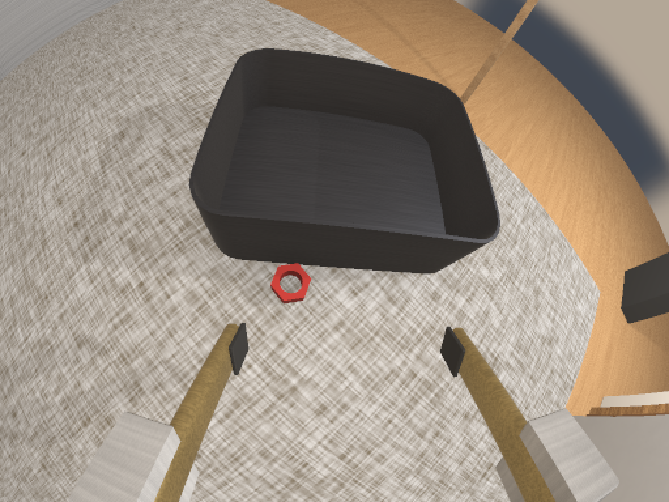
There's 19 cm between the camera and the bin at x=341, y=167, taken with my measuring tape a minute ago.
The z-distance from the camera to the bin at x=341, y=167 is 19 cm.
